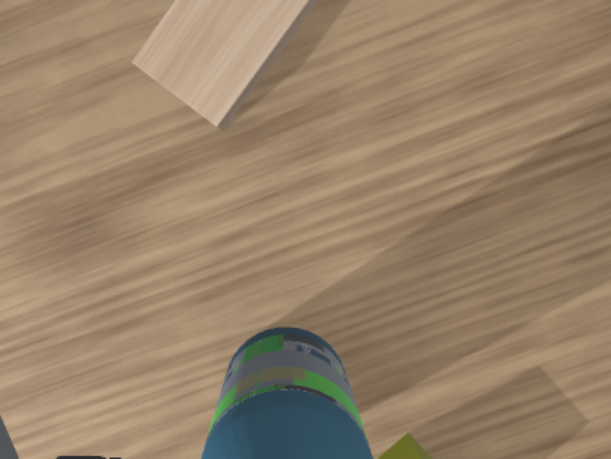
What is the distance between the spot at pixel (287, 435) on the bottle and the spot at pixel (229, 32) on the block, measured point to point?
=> approximately 6.5 inches
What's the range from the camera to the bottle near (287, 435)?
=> approximately 7.1 inches
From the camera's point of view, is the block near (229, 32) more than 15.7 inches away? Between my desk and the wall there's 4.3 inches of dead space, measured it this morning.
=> no
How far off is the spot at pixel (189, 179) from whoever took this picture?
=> approximately 11.2 inches
